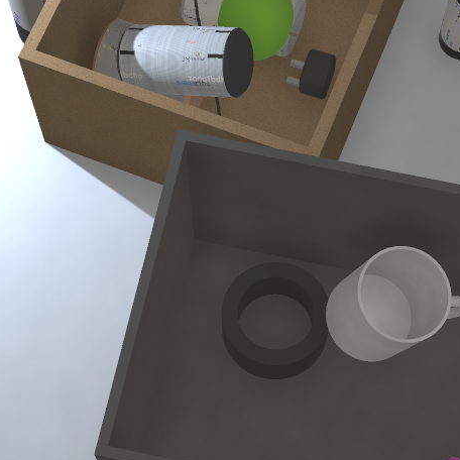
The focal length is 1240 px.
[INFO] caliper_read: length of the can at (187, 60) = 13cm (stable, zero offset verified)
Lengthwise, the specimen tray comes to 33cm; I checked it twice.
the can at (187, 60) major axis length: 13cm
